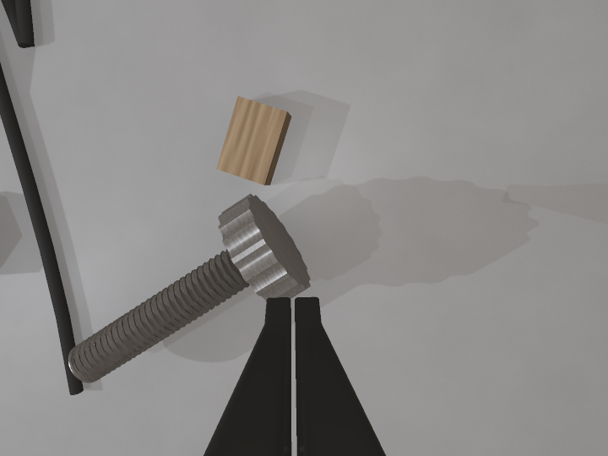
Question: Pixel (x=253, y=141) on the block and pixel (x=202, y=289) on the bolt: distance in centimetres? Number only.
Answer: 7

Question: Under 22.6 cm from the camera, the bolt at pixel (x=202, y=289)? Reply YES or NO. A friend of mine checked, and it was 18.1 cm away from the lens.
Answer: YES

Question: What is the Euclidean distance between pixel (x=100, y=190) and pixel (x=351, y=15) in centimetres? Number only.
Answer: 15.1

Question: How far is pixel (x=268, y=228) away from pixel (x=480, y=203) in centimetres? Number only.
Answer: 9.8

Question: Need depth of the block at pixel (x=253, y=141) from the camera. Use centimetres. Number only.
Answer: 19.1

